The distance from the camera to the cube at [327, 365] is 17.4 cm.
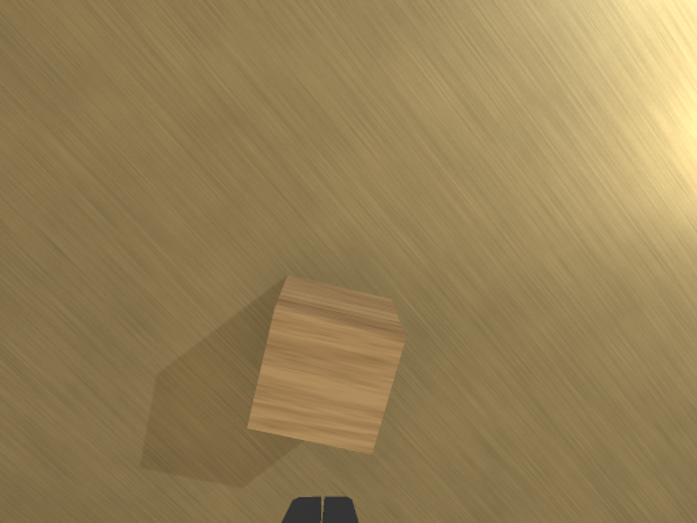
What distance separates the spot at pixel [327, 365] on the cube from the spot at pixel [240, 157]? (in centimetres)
9.1 cm.
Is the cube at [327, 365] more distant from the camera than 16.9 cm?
Yes.
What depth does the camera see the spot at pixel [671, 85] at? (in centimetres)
20 cm.
